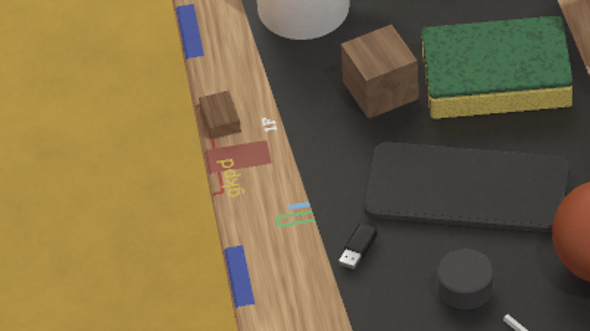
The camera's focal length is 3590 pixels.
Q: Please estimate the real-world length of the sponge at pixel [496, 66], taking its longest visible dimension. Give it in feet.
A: ~0.4 feet
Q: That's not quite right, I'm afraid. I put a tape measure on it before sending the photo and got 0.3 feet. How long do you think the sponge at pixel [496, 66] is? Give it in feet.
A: 0.3 feet
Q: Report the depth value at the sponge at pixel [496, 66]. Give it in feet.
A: ~7.5 feet
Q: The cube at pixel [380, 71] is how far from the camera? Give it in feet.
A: ~7.5 feet
